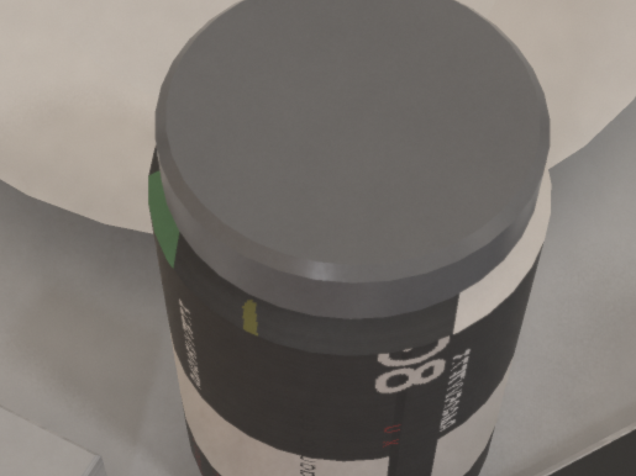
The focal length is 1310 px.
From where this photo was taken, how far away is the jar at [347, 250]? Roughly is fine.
20 cm
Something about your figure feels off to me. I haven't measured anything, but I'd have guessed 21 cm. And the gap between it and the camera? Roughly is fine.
20 cm
